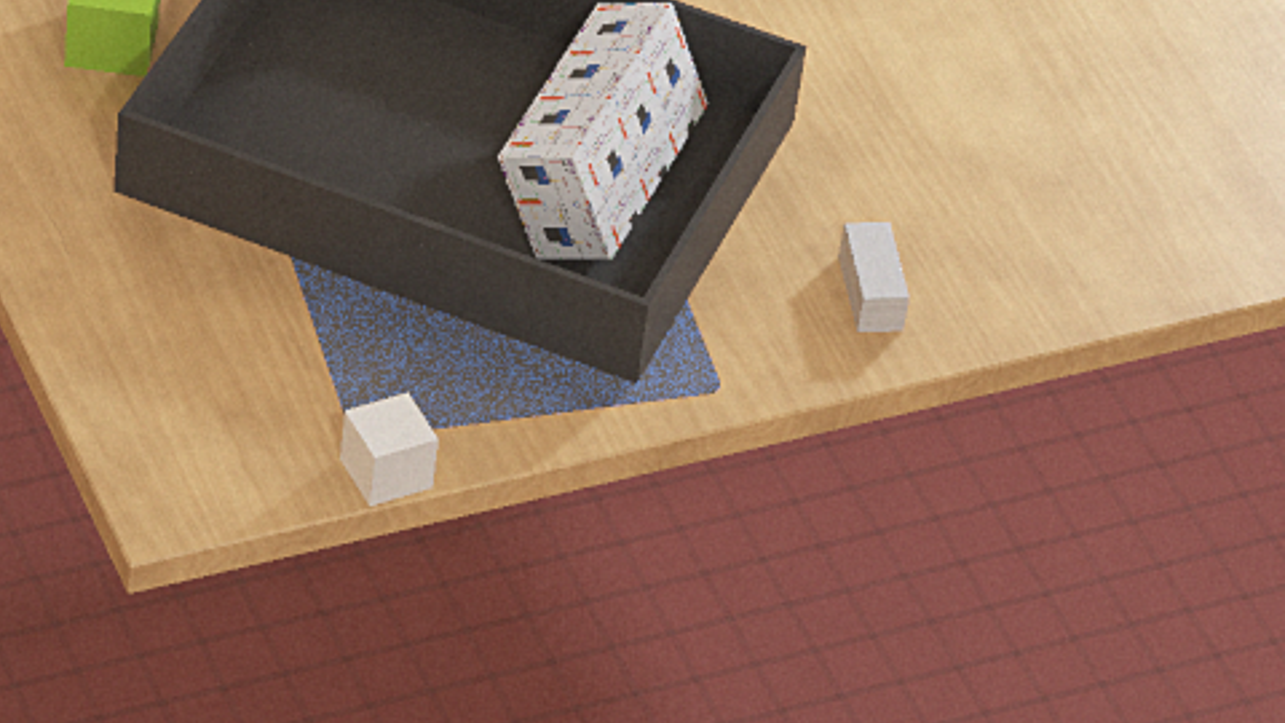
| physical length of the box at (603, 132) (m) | 0.2 |
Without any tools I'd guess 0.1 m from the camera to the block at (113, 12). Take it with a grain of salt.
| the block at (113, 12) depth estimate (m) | 4.2 |
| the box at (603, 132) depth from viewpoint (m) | 4.1 |
